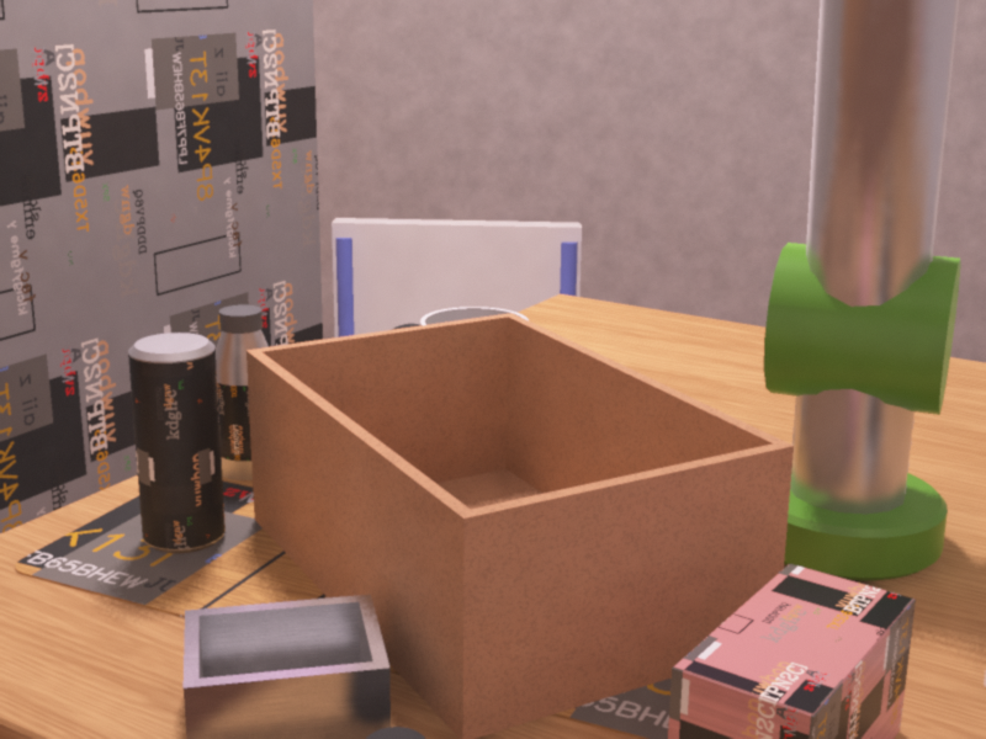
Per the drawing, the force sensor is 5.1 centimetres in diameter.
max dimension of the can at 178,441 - 13.9 centimetres
